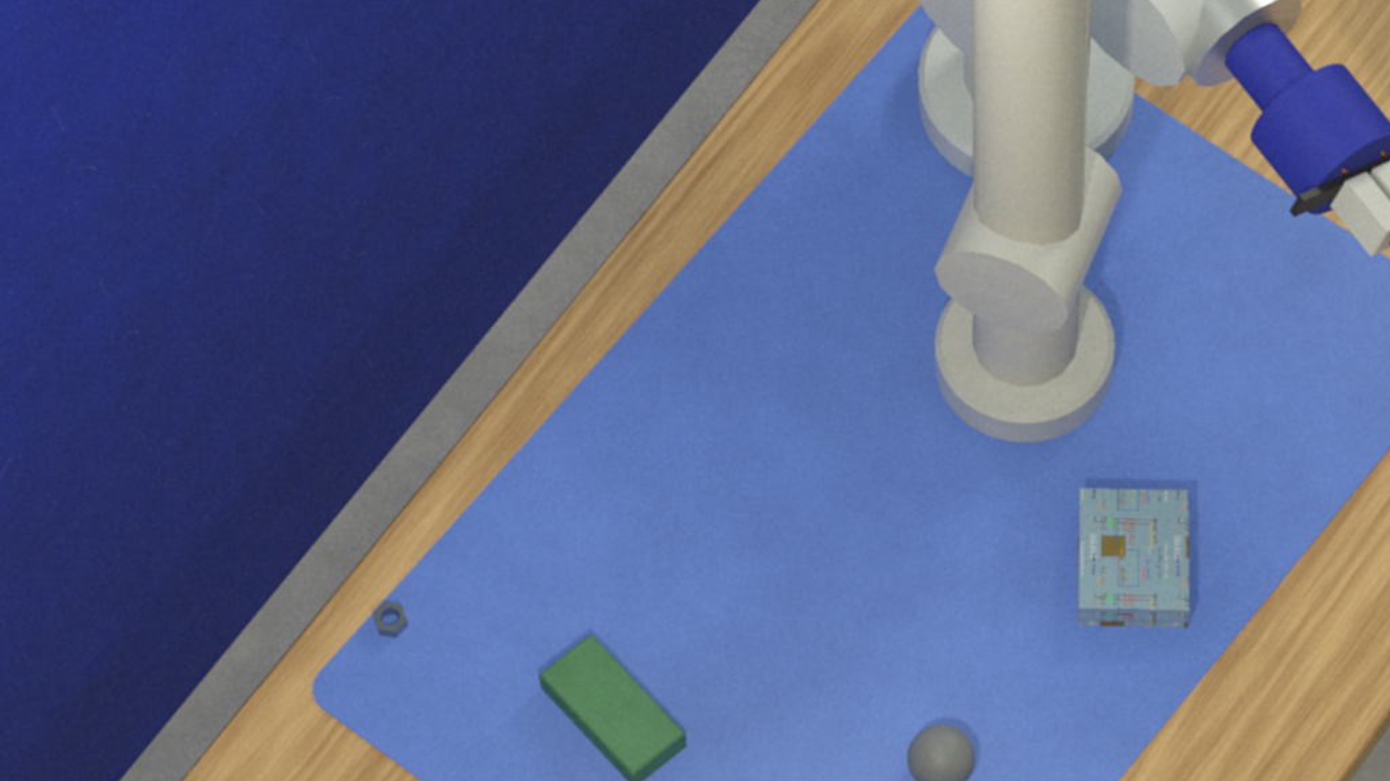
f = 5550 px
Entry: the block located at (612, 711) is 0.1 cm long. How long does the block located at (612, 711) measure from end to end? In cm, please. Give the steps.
0.1 cm can't be right, so I'll go by the picture.
Depth ~ 348.3 cm
Edges: (562, 656), (663, 764)
Span in pixels = sqrt((663 - 562)**2 + (764 - 656)**2) = 148 px
Physical span = depth * span in pixels / focal length = 348.3 * 148 / 5550 = 9.3 cm
